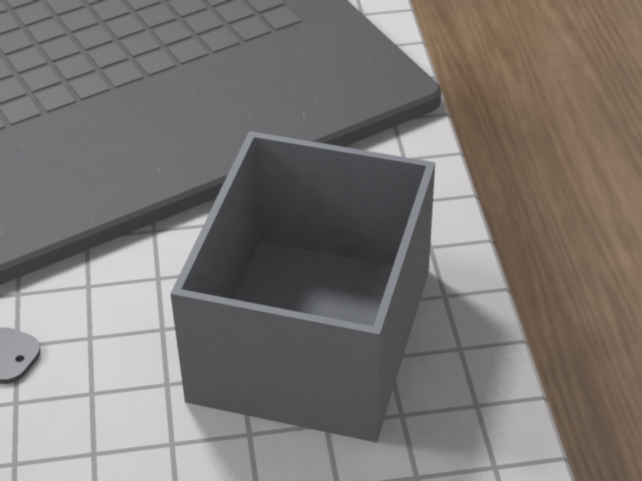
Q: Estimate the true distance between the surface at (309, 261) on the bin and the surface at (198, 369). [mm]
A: I get 94 mm.
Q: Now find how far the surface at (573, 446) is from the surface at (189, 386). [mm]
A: 855 mm or so.
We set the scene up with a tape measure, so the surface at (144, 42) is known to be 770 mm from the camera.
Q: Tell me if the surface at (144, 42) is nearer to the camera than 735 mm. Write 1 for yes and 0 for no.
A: 0
